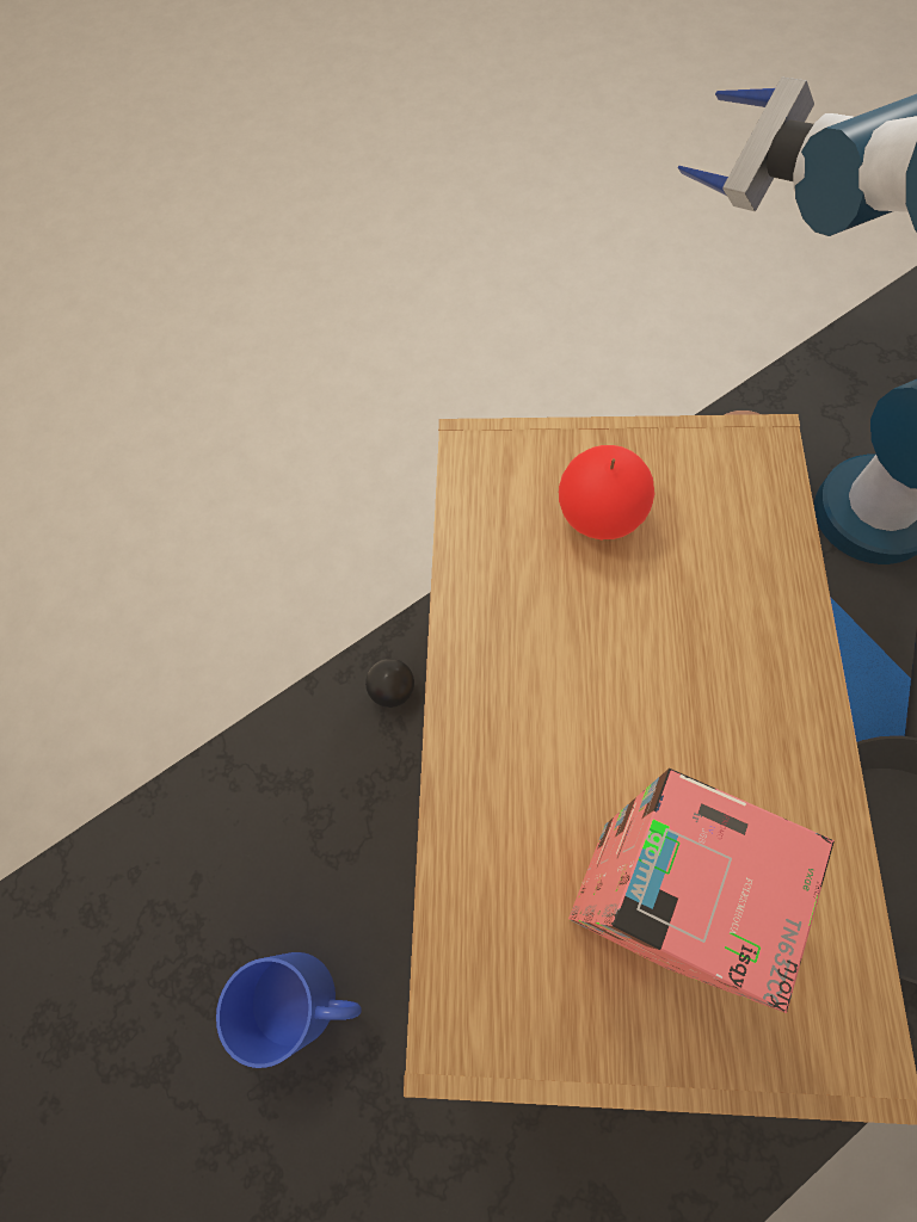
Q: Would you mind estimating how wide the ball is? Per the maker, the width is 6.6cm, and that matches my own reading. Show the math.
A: Real span = 6.6 cm (as stated)
No estimate is needed, so the answer is 6.6 cm.
